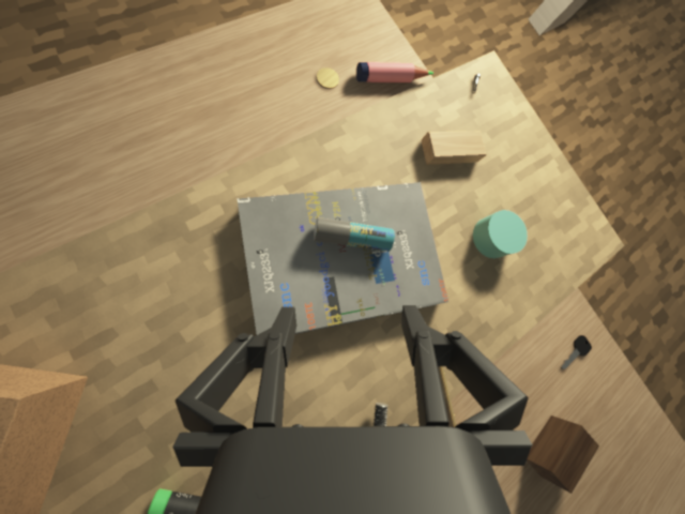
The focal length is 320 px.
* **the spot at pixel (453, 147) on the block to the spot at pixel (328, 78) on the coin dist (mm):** 154
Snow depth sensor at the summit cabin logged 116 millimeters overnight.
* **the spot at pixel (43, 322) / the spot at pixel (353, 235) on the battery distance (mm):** 250
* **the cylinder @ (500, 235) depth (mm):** 325
